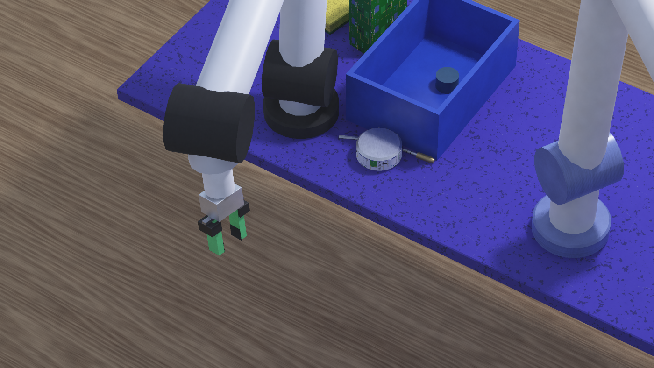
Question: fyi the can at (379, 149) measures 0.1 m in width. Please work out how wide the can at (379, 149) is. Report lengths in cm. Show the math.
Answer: True span ~ 10.0 cm (given)
So the width is 10.0 cm.
